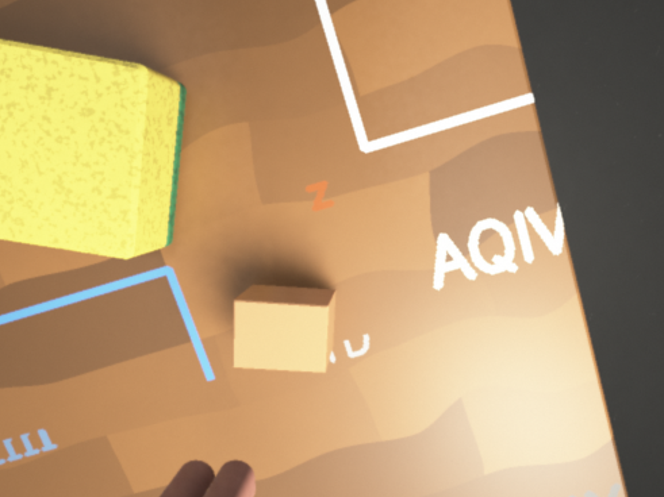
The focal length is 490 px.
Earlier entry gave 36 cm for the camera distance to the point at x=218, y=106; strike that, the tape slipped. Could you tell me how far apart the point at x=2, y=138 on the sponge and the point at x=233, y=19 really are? roughly 10.2 cm
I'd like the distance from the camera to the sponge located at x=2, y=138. roughly 20.4 cm
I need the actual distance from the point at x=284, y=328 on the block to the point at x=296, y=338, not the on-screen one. roughly 0.6 cm
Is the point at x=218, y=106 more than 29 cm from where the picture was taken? no
